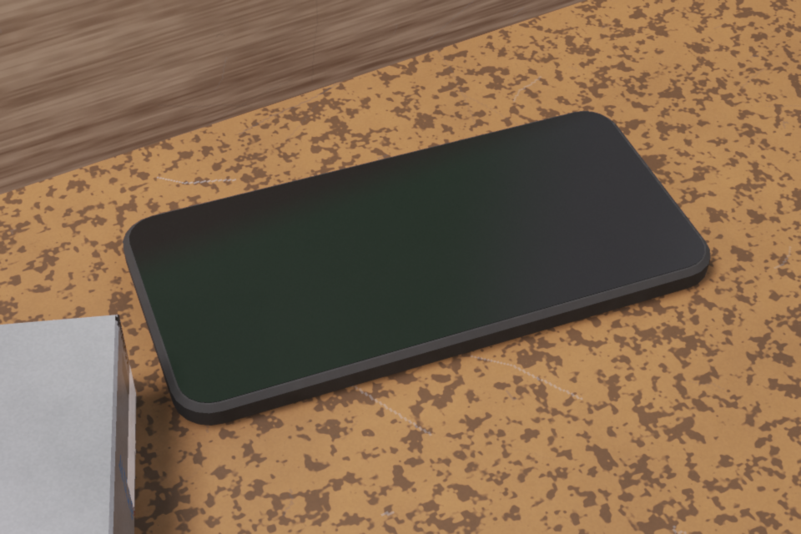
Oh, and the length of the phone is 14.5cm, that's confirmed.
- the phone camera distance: 34cm
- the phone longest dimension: 14.5cm
